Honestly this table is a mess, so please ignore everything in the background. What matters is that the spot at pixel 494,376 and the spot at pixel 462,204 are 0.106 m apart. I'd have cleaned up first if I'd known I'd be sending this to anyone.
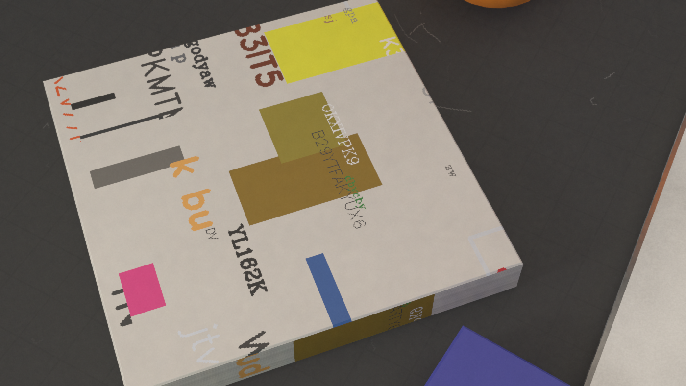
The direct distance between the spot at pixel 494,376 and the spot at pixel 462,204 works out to 0.106 m.
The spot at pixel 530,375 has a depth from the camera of 0.483 m.
